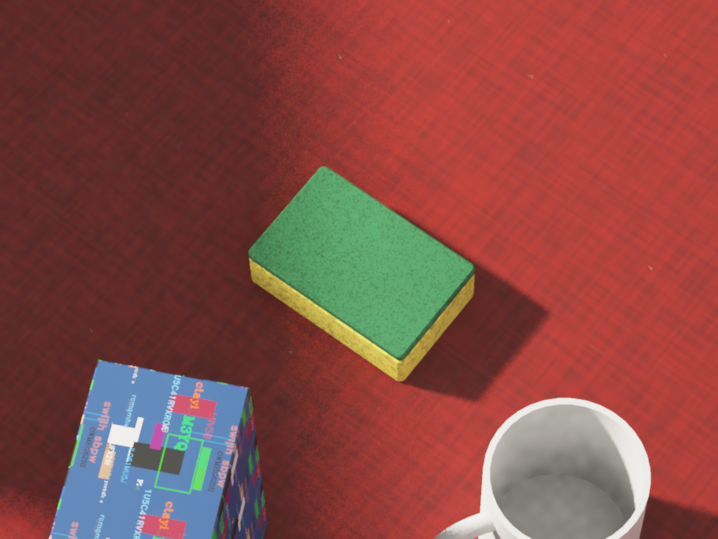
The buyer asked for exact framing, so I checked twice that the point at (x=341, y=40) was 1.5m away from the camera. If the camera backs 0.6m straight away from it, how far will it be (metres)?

2.1m

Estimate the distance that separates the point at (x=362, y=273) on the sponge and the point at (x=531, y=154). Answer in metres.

roughly 0.13m

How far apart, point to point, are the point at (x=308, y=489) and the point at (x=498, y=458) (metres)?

roughly 0.12m

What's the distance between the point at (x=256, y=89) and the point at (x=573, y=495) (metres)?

roughly 0.29m

